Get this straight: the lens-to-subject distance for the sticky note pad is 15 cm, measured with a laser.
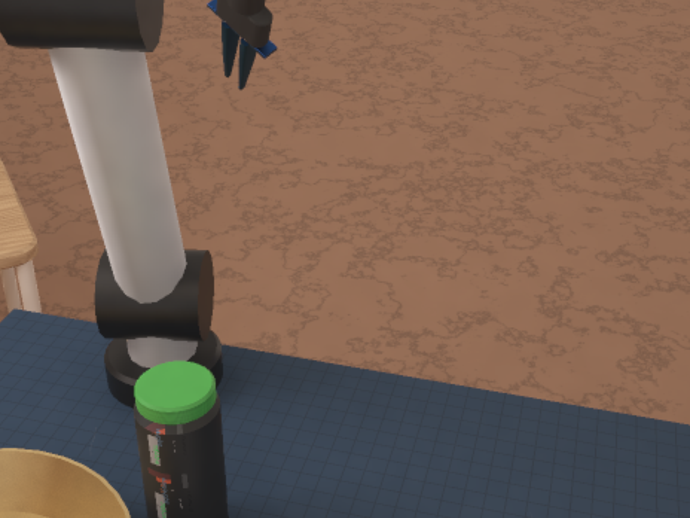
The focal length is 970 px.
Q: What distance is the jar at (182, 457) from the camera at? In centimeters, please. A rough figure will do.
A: 67 cm.
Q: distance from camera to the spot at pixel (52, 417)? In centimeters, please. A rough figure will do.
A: 86 cm.
